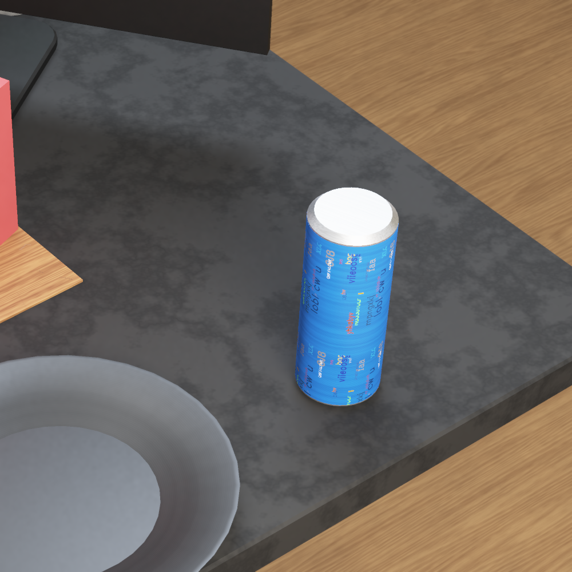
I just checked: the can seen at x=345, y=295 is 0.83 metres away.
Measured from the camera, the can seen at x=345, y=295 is 0.83 metres away.
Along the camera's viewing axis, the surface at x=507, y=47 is 2.204 metres out.
